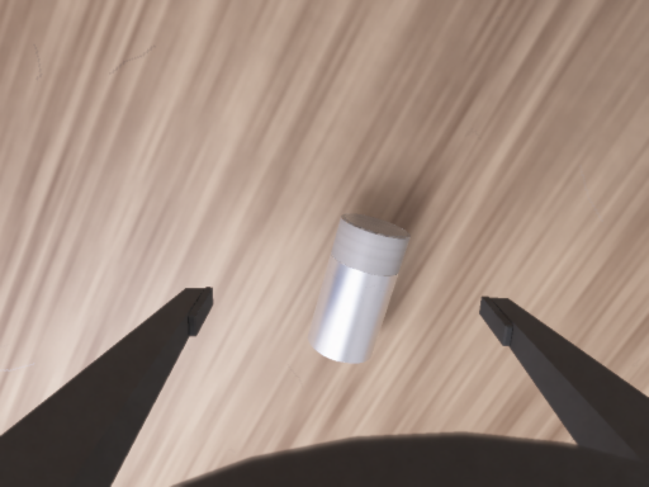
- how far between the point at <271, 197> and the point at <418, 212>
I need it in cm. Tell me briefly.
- approx 5.7 cm
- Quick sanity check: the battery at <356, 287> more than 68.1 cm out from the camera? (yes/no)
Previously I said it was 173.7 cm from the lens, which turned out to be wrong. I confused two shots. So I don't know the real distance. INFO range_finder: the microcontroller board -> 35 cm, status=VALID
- No
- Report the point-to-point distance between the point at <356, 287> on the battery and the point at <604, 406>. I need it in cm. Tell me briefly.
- Somewhere around 8.7 cm.
